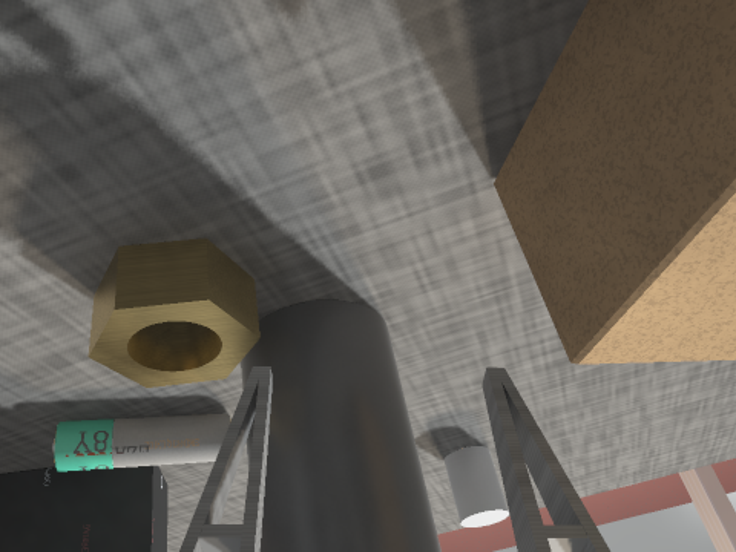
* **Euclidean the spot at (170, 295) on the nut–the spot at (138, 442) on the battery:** 7.8 centimeters
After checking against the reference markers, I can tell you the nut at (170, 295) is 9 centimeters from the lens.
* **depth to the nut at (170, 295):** 9 centimeters
